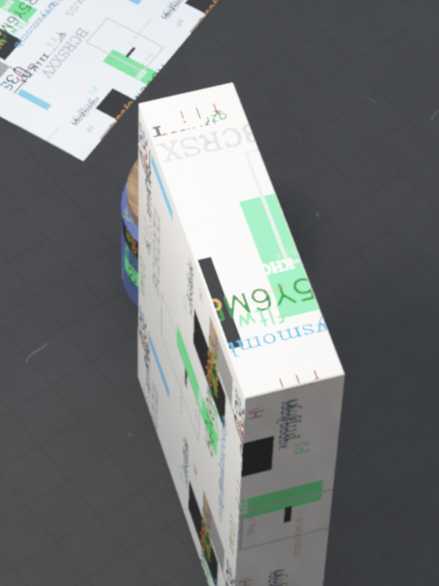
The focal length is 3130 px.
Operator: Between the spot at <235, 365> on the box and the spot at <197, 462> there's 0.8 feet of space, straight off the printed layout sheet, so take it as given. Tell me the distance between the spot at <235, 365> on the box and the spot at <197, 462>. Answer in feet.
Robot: 0.8
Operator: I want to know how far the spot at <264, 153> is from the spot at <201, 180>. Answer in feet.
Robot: 1.5
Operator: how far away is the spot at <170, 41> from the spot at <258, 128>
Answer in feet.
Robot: 0.4
